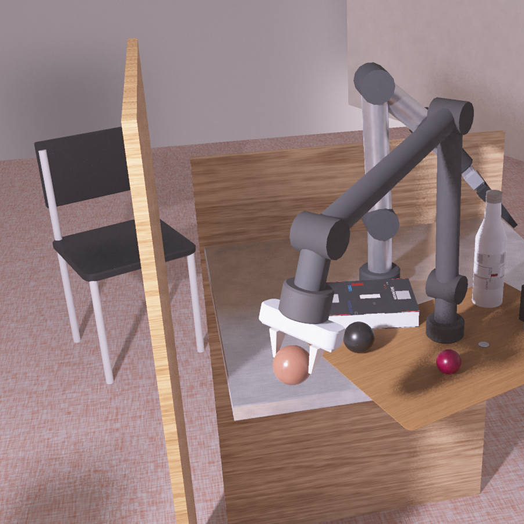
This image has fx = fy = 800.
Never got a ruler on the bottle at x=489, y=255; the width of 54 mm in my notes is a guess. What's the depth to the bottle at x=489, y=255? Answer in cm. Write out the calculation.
Physical size ≈ 5.8 cm
Opposite edges: (475, 247), (506, 249)
Size in the image = sqrt((506 - 475)^2 + (249 - 247)^2) = 31 px
Distance from the camera = focal length * physical size / size in the image = 800 * 5.8 / 31 = 149.7 cm
